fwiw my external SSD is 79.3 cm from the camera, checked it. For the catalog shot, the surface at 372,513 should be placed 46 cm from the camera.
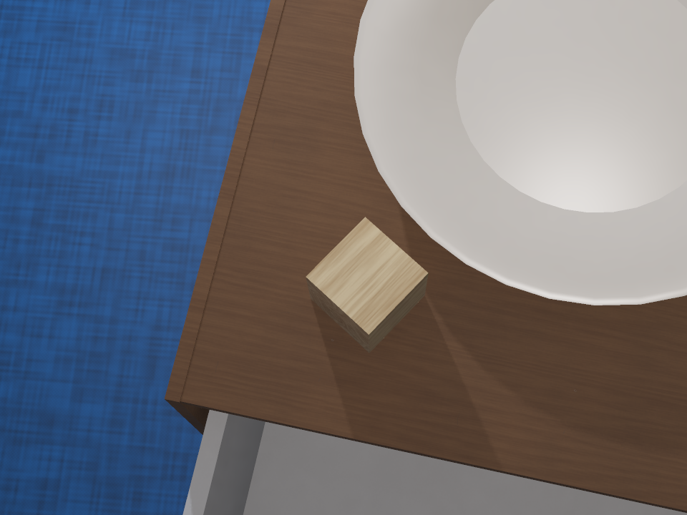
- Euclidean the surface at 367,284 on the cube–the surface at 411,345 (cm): 3.9
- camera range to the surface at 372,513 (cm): 56.5
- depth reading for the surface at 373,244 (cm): 40.7
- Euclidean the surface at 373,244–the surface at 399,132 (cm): 5.5
